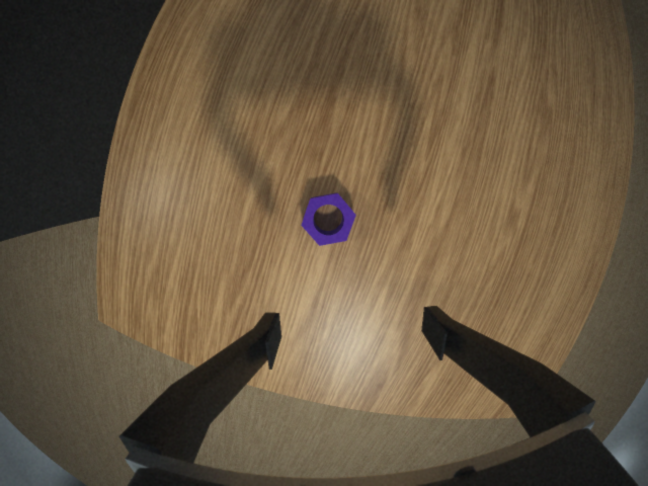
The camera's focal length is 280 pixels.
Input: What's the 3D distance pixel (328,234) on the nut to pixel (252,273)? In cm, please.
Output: Around 6.8 cm
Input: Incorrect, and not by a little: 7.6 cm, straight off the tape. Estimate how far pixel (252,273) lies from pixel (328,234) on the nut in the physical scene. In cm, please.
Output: 7.6 cm
